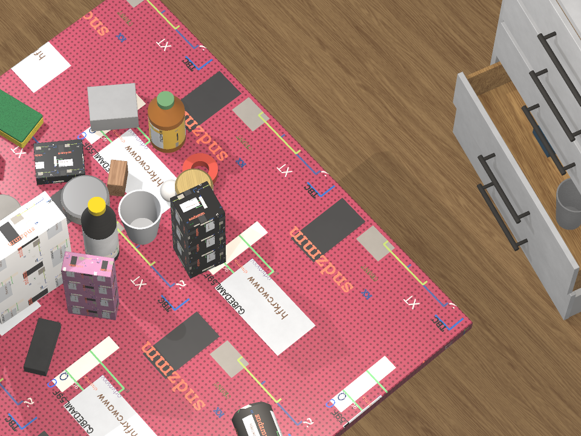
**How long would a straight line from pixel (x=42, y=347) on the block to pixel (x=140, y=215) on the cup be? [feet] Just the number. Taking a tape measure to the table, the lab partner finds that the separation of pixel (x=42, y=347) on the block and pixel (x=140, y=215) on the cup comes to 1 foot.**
1

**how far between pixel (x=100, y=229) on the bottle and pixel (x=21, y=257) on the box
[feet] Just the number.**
0.5

